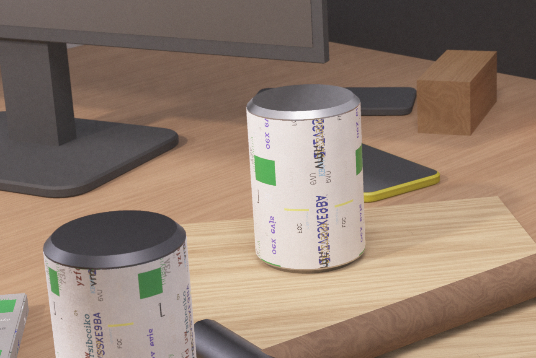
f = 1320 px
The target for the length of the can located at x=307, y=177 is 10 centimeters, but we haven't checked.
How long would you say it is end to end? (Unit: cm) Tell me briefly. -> My estimate is 12.6 centimeters.
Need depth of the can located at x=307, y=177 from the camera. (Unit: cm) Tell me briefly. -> About 83.7 centimeters.
